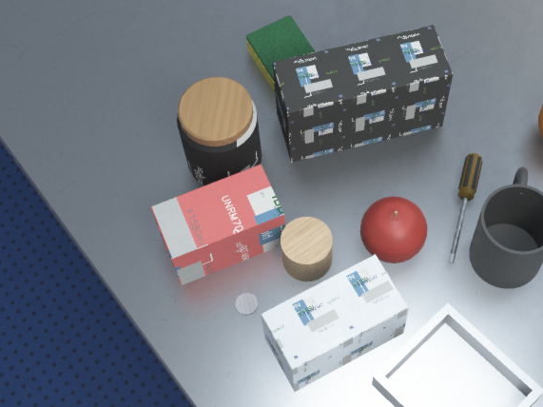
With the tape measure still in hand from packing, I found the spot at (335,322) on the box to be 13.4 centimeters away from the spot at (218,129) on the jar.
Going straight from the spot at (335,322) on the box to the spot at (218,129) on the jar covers 13.4 centimeters.
